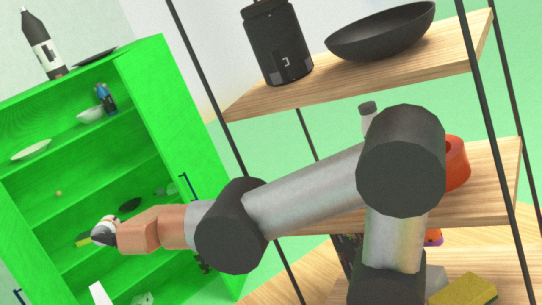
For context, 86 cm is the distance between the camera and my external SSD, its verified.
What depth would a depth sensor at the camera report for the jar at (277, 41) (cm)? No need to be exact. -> Roughly 76 cm
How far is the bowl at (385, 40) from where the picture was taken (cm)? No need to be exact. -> Roughly 66 cm
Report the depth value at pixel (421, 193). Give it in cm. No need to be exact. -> Roughly 56 cm
